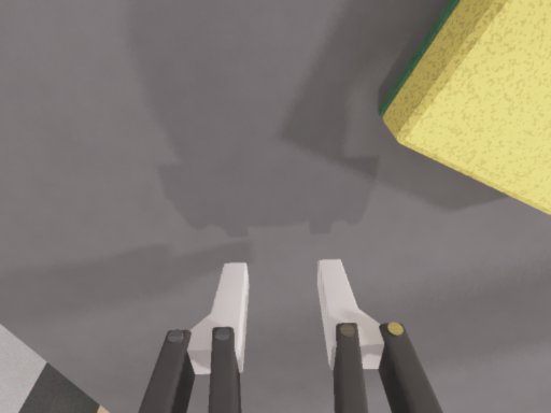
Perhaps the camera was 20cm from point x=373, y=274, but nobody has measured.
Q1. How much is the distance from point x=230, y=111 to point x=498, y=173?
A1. 9cm

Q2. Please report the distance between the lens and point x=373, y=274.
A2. 18cm

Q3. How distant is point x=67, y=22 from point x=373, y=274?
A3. 17cm

